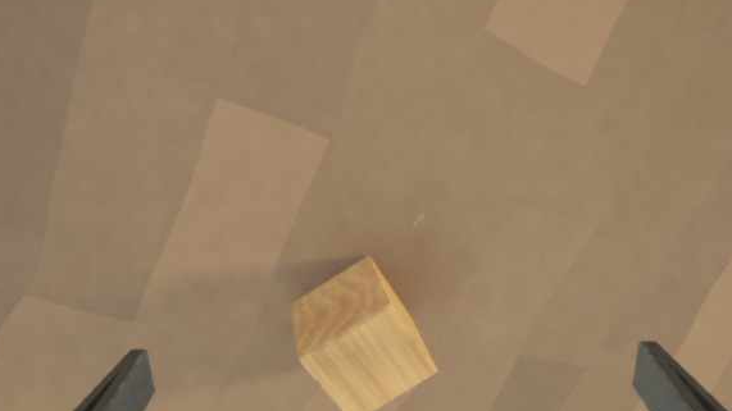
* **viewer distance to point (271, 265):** 5 inches
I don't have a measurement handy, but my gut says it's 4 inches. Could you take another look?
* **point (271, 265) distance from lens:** 5 inches
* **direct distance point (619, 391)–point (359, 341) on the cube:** 4 inches
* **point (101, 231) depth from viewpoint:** 5 inches
